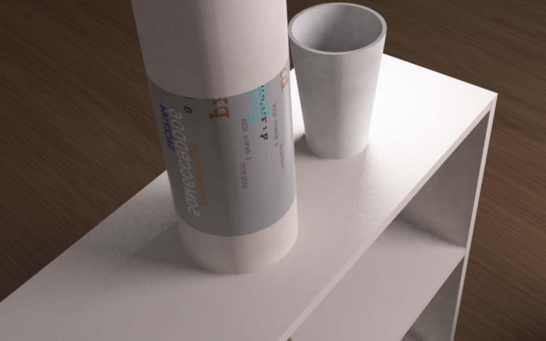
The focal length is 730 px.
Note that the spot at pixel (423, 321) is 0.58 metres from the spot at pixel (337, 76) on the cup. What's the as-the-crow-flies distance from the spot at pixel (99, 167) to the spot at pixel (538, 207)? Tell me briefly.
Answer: Straight line: 0.872 metres.
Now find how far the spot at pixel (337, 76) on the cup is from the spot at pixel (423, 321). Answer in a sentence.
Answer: The stated value is 0.58 metres.
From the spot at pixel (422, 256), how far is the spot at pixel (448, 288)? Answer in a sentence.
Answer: I get 0.106 metres.
